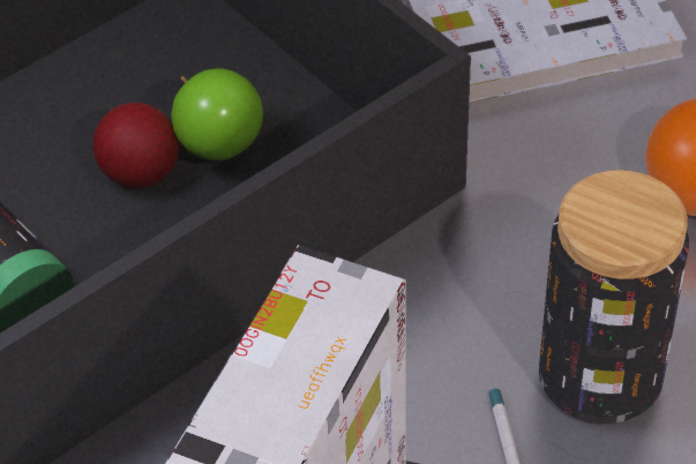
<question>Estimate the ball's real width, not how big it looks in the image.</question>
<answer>Roughly 5.6 centimeters.</answer>
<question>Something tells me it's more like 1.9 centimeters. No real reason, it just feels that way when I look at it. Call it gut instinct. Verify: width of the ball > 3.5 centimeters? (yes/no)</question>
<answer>Yes.</answer>
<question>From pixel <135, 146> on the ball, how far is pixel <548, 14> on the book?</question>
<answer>Roughly 32.2 centimeters.</answer>
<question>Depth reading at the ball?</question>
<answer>Roughly 119.1 centimeters.</answer>
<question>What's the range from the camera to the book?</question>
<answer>Roughly 131.2 centimeters.</answer>
